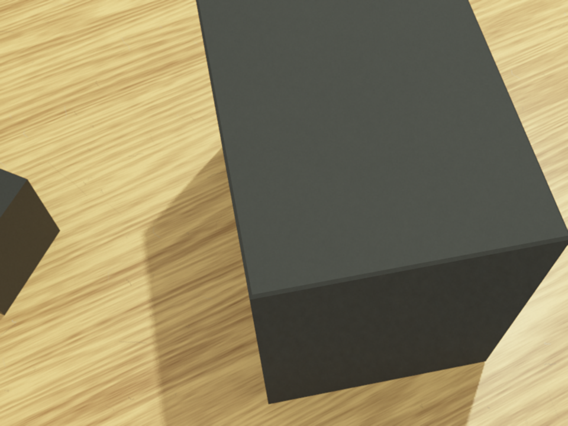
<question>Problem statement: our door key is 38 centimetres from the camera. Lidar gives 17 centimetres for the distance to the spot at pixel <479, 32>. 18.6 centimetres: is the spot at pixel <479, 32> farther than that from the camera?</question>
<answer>no</answer>
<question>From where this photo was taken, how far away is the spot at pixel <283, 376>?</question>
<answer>approximately 18.7 centimetres</answer>
